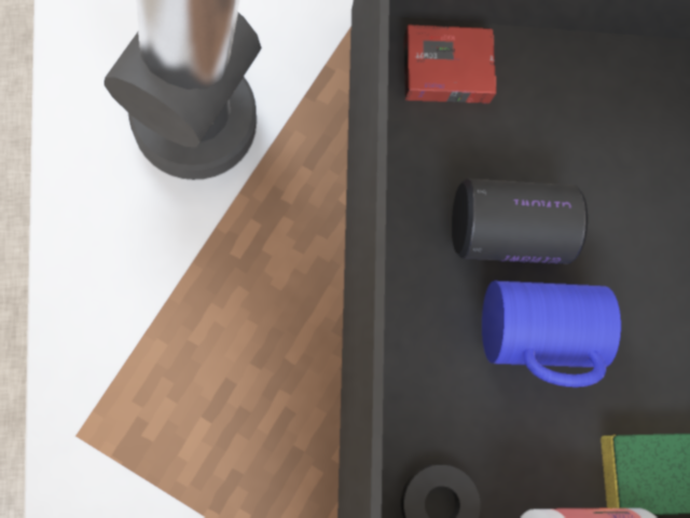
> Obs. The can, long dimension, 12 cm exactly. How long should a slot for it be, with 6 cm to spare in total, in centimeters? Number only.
18
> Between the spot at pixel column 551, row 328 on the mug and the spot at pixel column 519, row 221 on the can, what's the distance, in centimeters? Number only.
10
